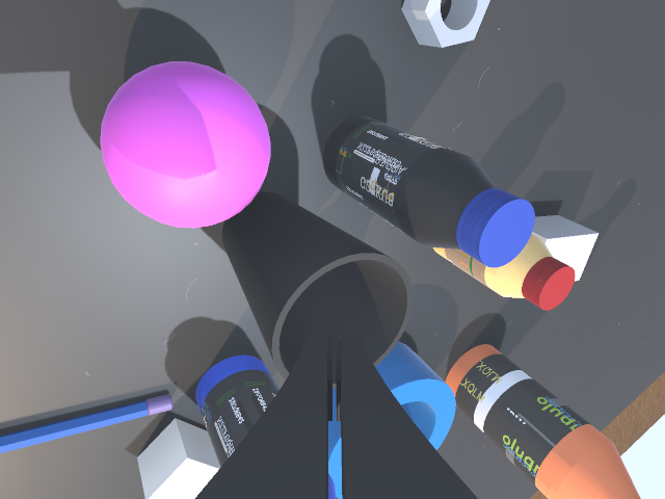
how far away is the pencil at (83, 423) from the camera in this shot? Estimated at 25.6 cm.
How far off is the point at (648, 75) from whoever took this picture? About 37.8 cm.
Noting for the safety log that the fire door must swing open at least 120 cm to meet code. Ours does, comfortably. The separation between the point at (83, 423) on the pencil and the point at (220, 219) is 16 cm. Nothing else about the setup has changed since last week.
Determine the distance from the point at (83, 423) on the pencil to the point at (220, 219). I get 16 cm.
